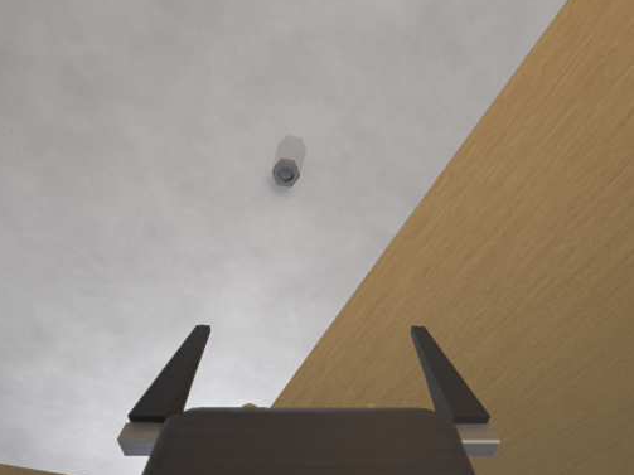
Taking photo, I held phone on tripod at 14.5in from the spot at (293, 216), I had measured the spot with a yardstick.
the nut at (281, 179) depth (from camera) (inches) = 13.3
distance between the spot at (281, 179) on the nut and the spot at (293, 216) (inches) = 2
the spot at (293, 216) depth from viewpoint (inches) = 14.5
